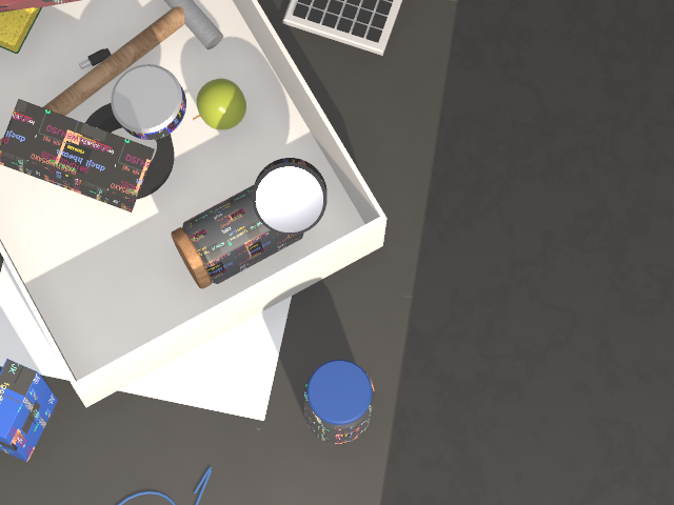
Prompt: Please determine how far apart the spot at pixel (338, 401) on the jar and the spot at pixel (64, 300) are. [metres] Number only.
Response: 0.37

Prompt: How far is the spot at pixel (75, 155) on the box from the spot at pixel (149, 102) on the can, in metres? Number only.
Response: 0.13

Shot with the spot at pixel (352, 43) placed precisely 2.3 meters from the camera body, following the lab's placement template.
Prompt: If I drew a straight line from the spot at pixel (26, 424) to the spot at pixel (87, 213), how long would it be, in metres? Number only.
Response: 0.29

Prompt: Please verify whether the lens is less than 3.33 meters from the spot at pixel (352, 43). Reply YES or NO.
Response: YES.

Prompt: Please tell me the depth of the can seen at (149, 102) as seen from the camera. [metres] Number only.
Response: 2.19

